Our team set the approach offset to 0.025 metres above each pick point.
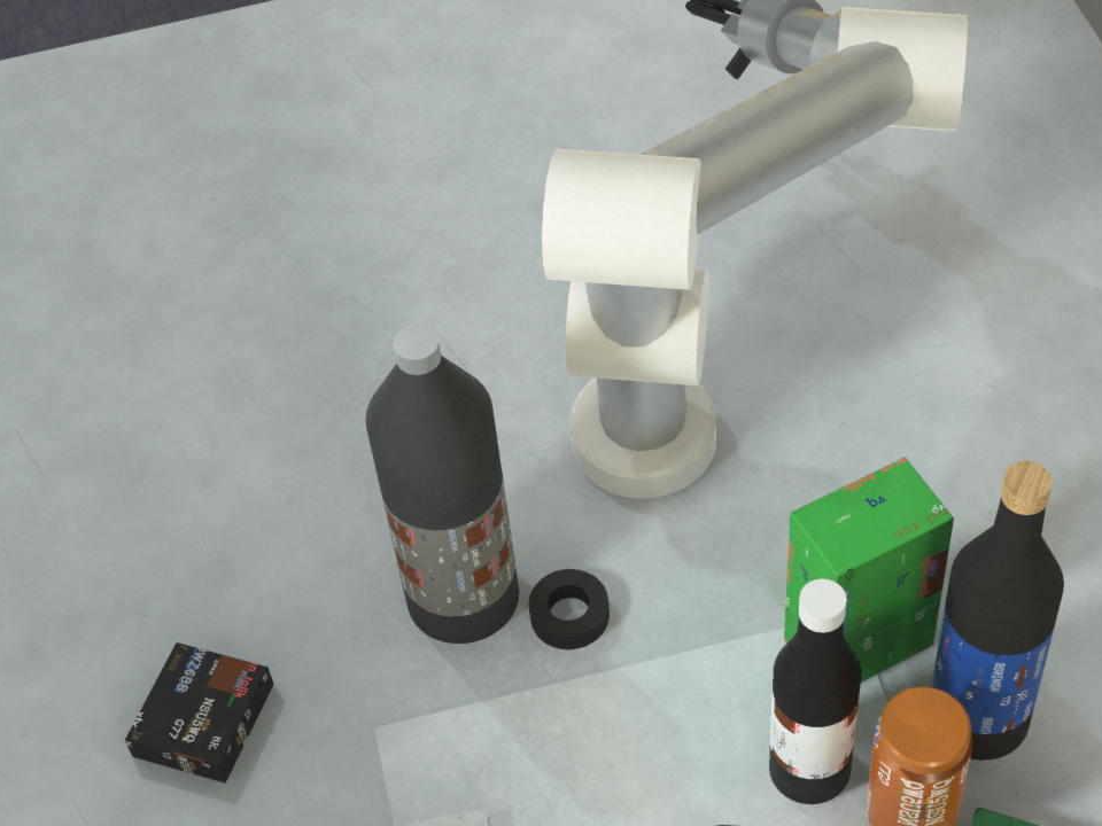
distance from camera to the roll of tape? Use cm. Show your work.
True size ≈ 6.1 cm
Edge pixels: (529, 609), (608, 609)
Size in pixels = 608 - 529 = 79 px
Focal length ≈ 2020 px
Distance = focal length * true size / size in pixels = 2020 * 6.1 / 79 = 156.0 cm
